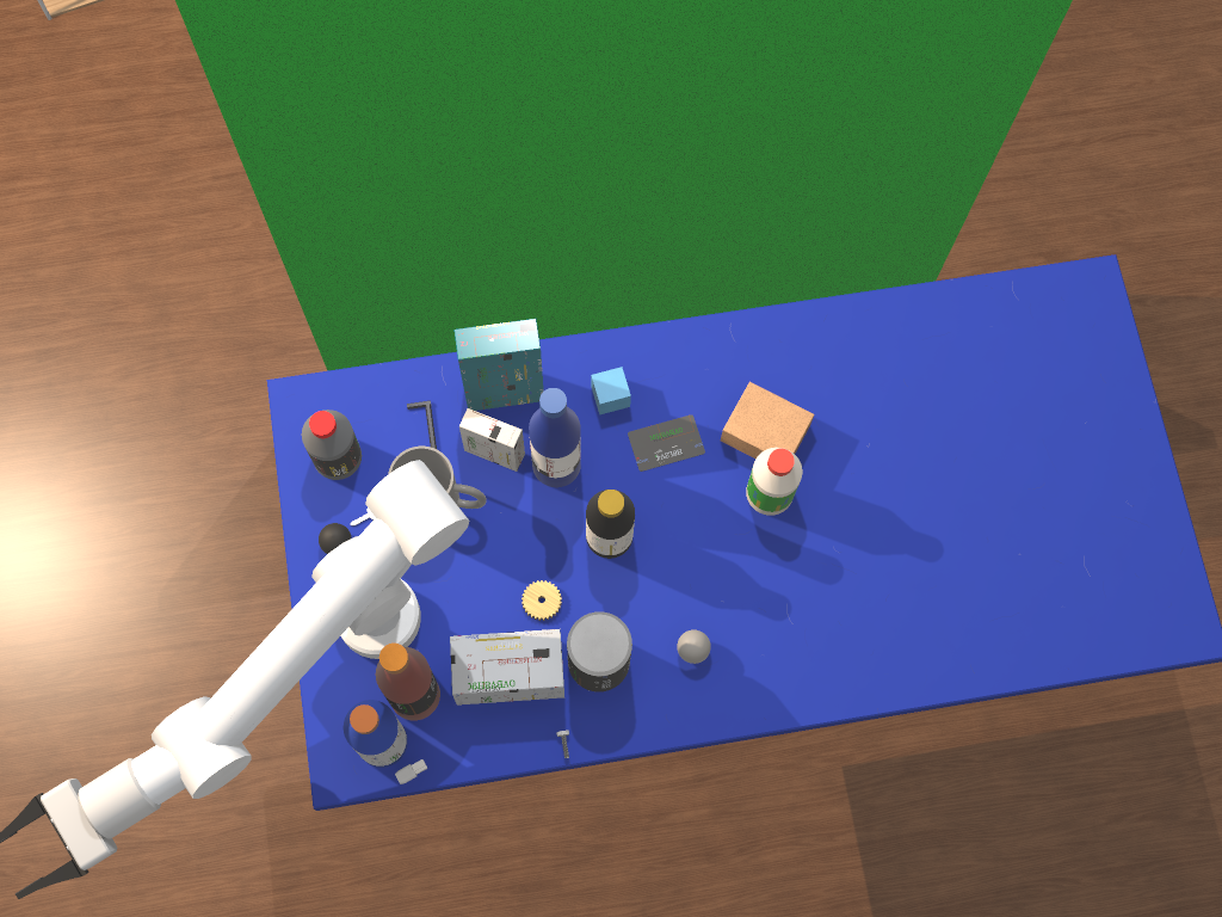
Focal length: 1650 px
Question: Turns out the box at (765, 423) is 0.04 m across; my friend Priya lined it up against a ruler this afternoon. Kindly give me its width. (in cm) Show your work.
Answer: True span = 4.0 cm (your figure)
Answer: 4.0 cm
